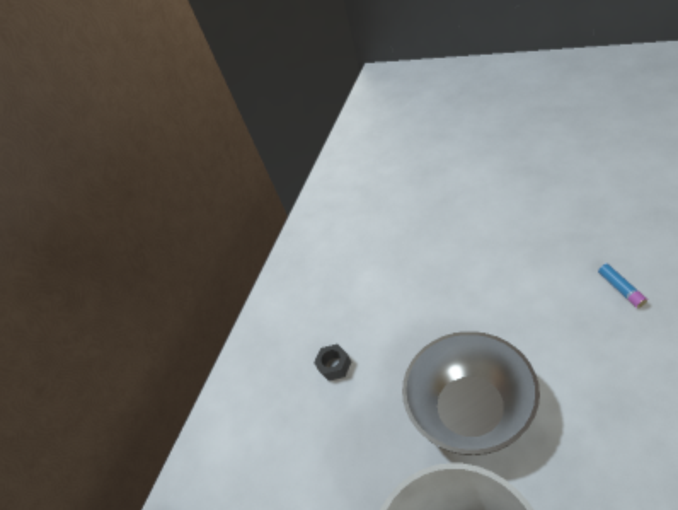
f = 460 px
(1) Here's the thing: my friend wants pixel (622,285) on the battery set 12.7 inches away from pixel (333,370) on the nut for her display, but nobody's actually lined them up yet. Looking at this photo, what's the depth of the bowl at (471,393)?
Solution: 13.1 inches, roughly.
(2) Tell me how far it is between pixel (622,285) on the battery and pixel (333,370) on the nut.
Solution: Looks like 9.5 inches.
